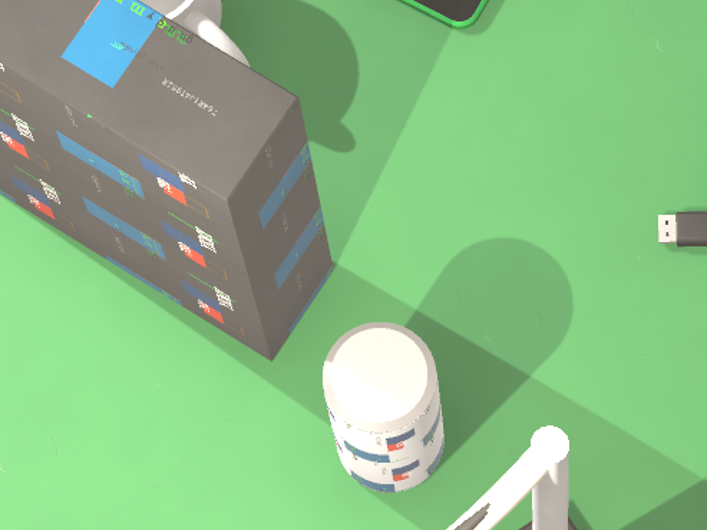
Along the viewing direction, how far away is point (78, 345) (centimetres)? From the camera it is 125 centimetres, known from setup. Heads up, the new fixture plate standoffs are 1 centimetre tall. 125 centimetres
